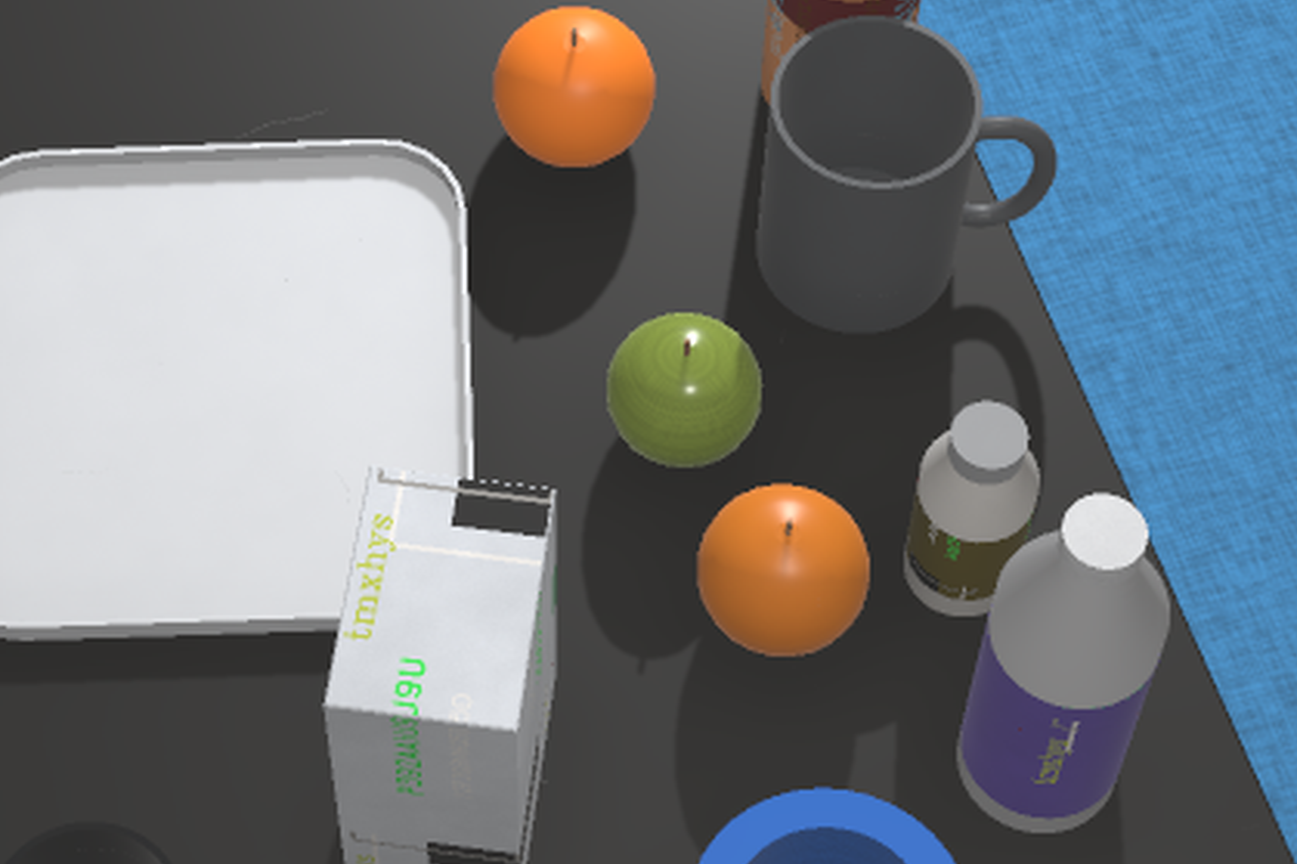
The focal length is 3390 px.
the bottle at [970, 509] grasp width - 0.04 m
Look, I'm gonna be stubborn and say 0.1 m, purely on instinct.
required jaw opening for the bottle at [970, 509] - 0.04 m
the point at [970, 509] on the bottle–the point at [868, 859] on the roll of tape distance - 0.14 m
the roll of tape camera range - 1.31 m
